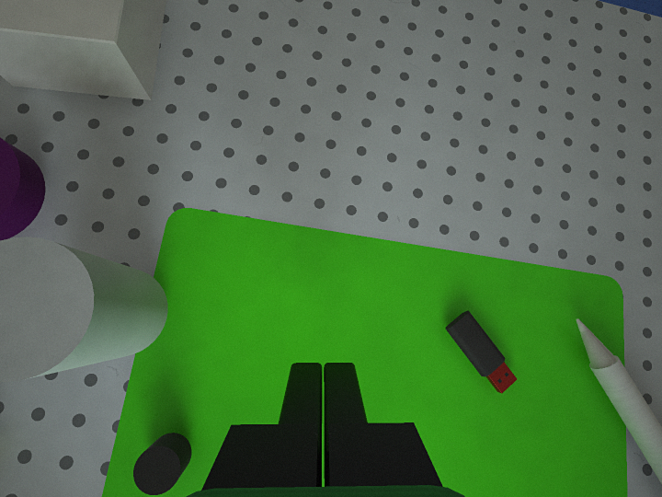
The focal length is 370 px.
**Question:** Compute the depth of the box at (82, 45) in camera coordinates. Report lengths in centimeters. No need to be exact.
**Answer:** 17

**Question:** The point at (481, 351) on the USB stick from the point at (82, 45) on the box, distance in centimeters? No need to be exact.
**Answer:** 25

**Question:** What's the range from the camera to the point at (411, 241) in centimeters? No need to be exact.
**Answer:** 21

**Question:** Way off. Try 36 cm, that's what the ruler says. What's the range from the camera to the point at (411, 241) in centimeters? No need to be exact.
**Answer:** 36

